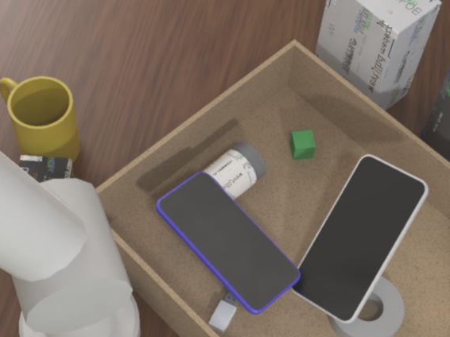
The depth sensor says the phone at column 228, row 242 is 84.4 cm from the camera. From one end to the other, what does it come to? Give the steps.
Distance from the camera = 84.4 cm (from the question)
Endpoints: (178, 186), (279, 296)
Apparent span = √((279 - 178)² + (296 - 186)²) = 149 px
Focal length ≈ 880 px
Actual span = distance from the camera × apparent span / focal length = 84.4 × 149 / 880 = 14.3 cm
